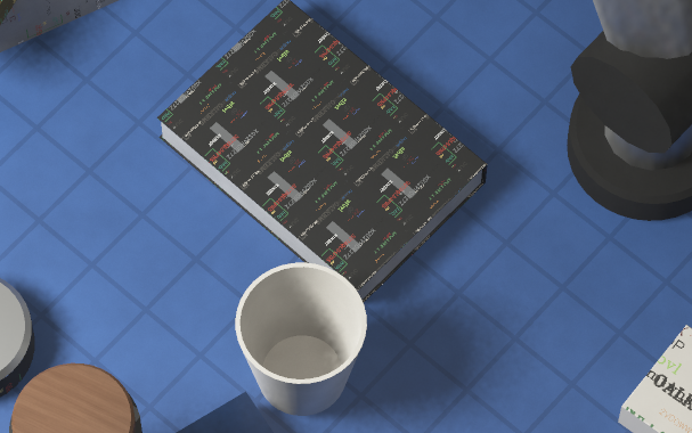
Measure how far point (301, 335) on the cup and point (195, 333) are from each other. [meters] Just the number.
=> 0.07
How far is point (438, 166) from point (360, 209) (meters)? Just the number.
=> 0.06
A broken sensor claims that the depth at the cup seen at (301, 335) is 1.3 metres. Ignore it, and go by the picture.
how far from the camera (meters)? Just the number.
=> 2.16
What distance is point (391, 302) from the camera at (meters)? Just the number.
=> 2.18
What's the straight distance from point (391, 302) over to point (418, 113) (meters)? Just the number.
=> 0.13
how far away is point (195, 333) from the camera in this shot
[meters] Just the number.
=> 2.17
